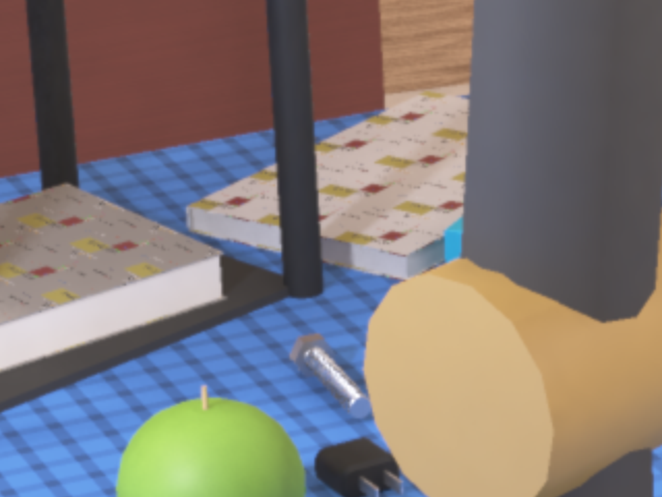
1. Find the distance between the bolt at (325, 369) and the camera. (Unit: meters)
Depth: 2.02 metres.
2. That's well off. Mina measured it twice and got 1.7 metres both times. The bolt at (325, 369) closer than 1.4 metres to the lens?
No.
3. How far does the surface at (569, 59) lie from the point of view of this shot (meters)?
The depth is 1.3 metres.
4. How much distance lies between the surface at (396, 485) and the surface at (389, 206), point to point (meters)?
0.3 metres
